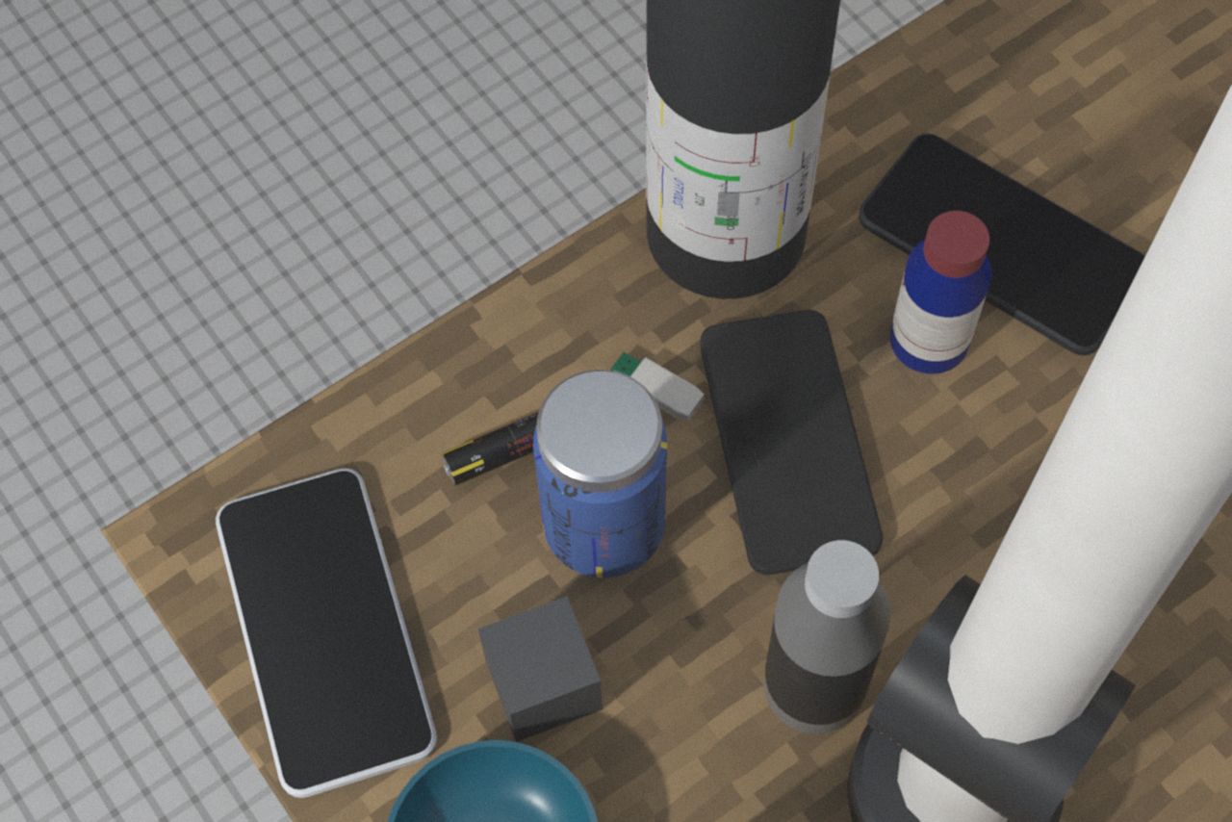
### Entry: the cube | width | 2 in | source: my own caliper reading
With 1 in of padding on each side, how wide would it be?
4 in

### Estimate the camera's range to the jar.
36 in

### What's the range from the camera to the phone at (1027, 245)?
44 in

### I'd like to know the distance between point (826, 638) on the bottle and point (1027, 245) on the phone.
13 in

